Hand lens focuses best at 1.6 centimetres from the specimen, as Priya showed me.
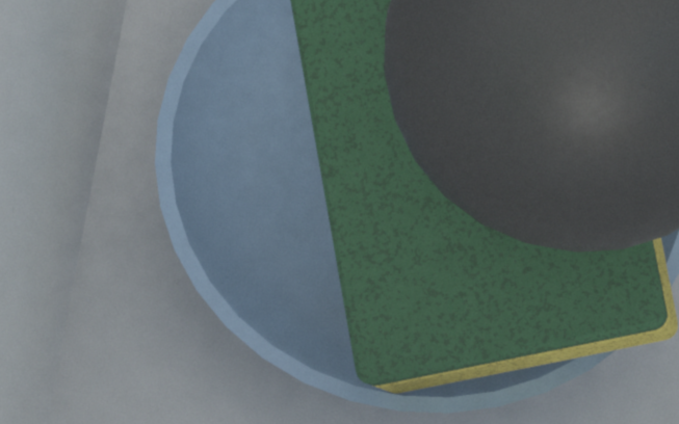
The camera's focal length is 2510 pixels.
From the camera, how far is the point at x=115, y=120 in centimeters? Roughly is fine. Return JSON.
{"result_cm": 51}

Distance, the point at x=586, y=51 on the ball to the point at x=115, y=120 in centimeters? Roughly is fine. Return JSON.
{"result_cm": 15}

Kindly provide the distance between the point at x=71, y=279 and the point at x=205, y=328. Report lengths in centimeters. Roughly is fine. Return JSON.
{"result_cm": 3}

